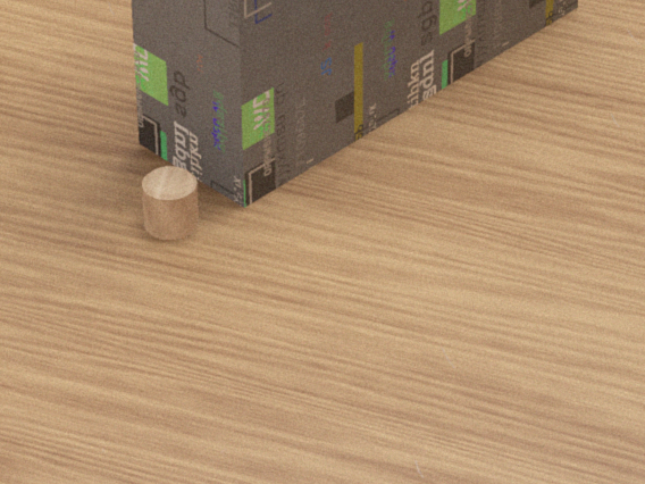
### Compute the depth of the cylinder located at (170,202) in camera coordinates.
113.1 cm

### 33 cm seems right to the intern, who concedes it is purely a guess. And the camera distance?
113.1 cm

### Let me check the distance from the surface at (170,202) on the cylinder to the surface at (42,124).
9.7 cm

